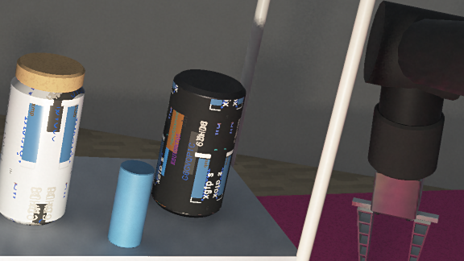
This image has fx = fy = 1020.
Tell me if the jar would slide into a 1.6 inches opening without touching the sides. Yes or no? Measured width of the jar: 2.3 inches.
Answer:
no
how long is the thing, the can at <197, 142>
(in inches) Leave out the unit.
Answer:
5.2
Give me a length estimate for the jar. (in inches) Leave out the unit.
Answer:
5.6
